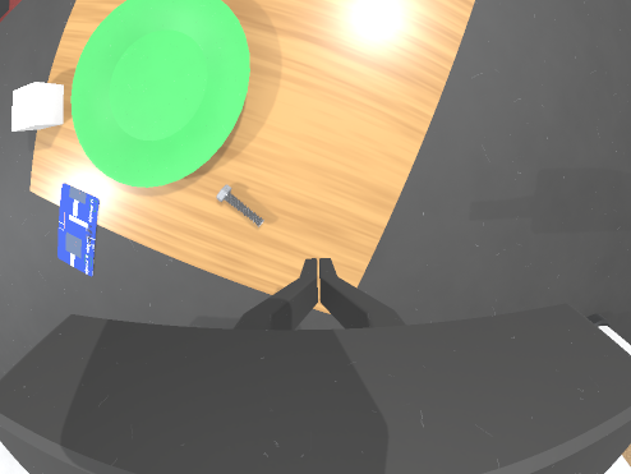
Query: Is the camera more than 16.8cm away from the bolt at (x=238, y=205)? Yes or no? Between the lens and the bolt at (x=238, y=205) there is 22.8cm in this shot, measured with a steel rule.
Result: yes
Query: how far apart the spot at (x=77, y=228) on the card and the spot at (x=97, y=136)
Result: It comes to 9.9cm.
